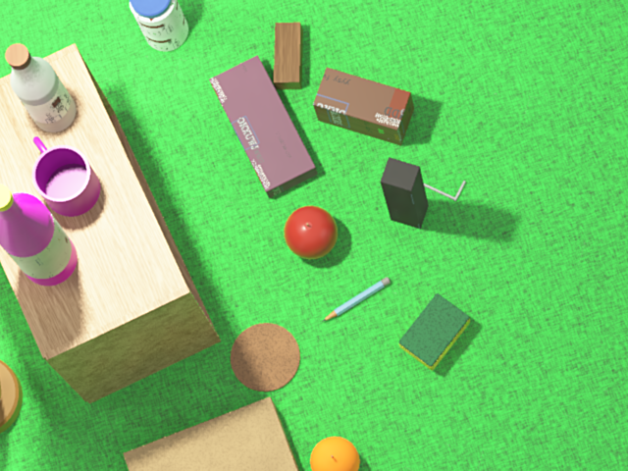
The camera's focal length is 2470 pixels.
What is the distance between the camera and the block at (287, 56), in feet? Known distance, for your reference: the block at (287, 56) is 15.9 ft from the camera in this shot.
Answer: 15.9
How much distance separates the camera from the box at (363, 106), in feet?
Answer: 15.6
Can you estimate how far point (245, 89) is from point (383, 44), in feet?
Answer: 0.9
